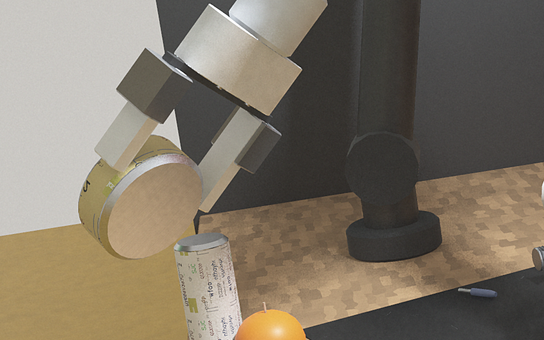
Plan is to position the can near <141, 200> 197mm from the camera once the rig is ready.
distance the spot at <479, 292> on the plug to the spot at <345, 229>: 398mm
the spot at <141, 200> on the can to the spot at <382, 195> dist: 728mm
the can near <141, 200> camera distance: 922mm
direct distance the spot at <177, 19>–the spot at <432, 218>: 529mm
